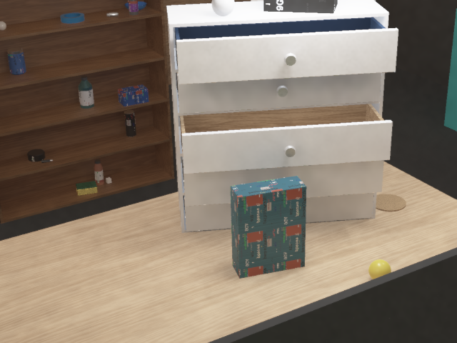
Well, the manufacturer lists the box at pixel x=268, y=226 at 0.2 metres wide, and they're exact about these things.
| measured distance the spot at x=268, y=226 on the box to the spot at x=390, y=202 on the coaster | 0.6 metres |
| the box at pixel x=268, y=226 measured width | 0.2 metres |
